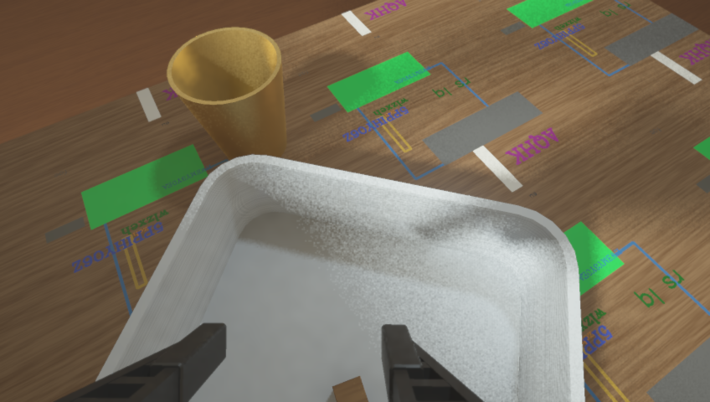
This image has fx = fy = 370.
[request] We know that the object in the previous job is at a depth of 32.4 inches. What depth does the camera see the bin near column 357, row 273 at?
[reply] In camera coordinates, the bin near column 357, row 273 has a depth of 10.7 inches.
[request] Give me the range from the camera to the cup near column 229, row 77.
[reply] The cup near column 229, row 77 sits 12.1 inches from the camera.
